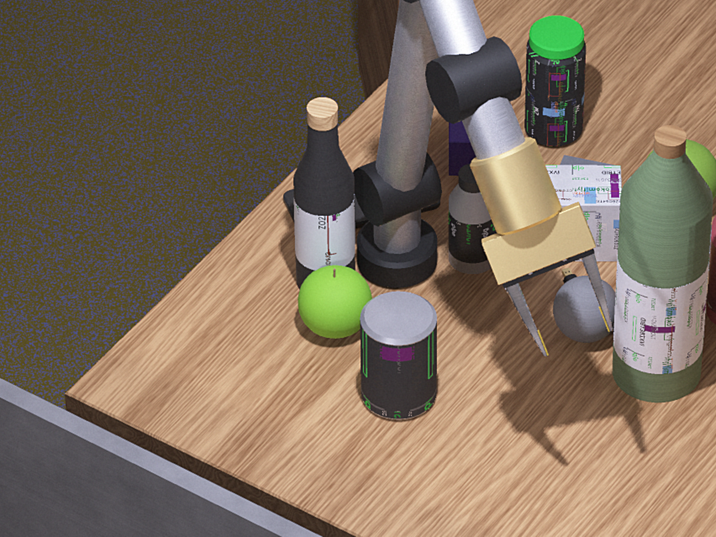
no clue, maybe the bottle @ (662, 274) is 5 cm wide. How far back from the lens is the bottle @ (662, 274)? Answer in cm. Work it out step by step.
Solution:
Actual size ≈ 8.7 cm
Endpoints: (617, 261), (708, 266)
Size in pixels = √((708 - 617)² + (266 - 261)²) = 91 px
Focal length ≈ 3980 px
Depth = focal length × actual size / size in pixels = 3980 × 8.7 / 91 = 380.5 cm
